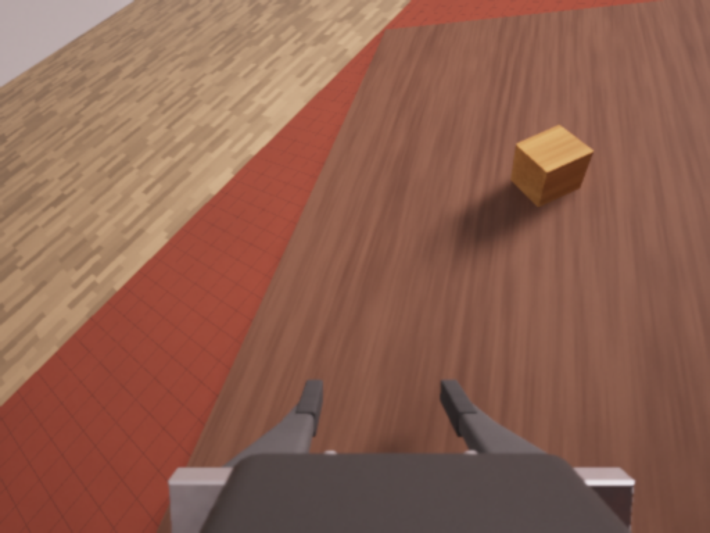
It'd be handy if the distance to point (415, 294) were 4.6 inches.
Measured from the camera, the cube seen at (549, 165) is 8 inches away.
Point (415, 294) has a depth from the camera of 8.3 inches.
